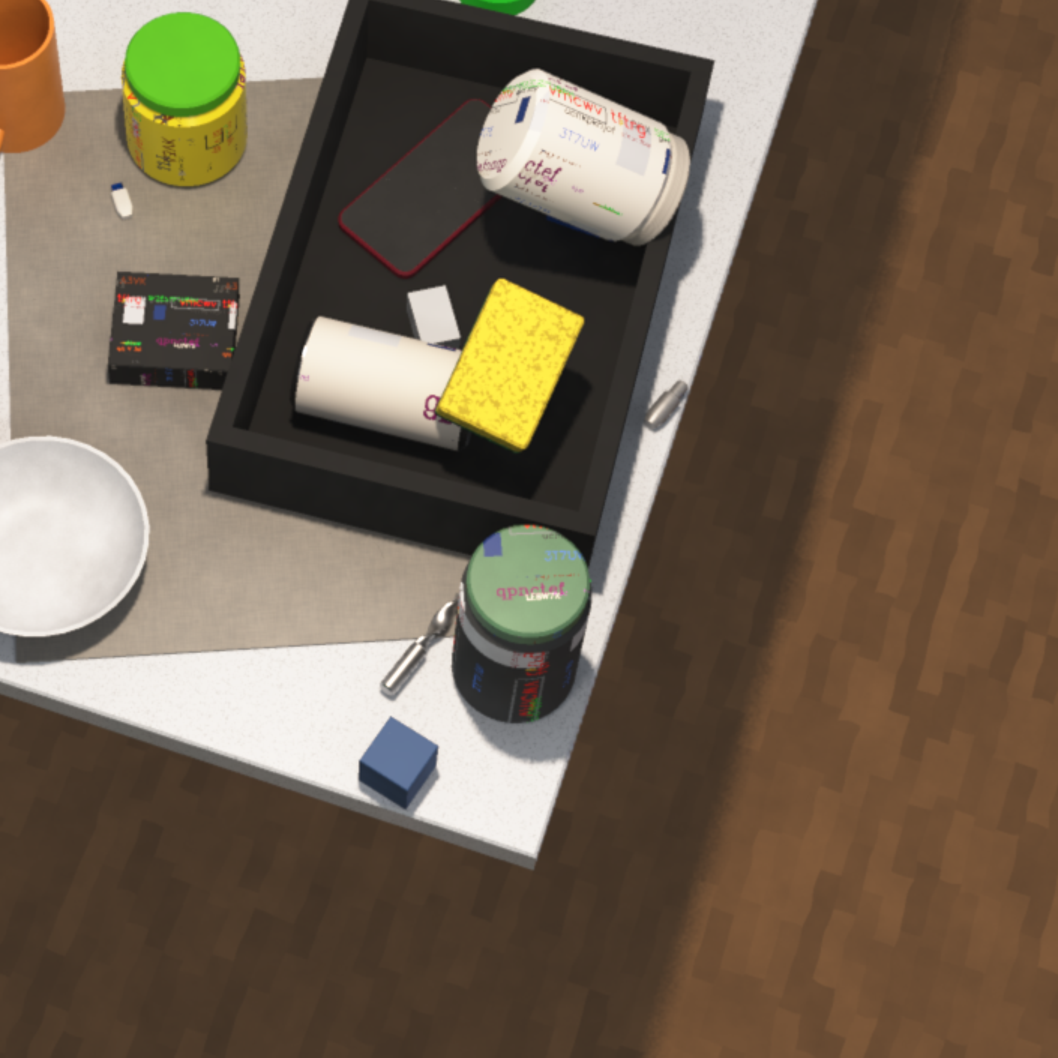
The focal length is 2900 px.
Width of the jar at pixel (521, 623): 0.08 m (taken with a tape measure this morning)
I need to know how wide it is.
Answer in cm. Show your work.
True size: about 8.0 cm (your figure)
Answer: 8.0 cm
